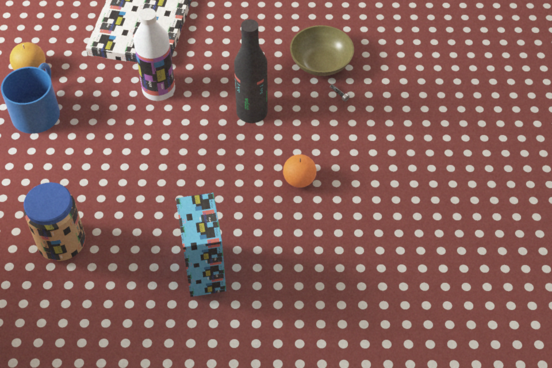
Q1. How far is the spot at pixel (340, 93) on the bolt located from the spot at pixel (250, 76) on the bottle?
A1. 0.22 m

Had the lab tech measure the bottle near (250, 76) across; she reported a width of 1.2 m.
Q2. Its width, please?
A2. I think there's been a mix-up: it looks like 0.06 m, not 1.2 m.

